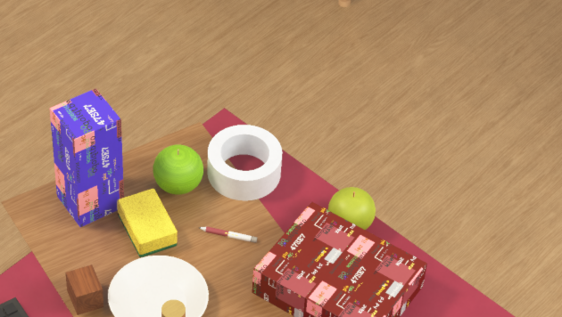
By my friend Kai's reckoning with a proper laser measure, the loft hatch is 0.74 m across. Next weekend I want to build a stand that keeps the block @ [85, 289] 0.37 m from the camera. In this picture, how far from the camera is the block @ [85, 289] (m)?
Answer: 2.36 m
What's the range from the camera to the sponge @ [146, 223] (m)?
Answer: 2.46 m
